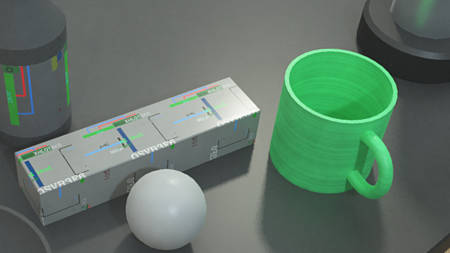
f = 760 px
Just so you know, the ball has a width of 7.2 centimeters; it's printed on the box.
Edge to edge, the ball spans 7.2 centimeters.
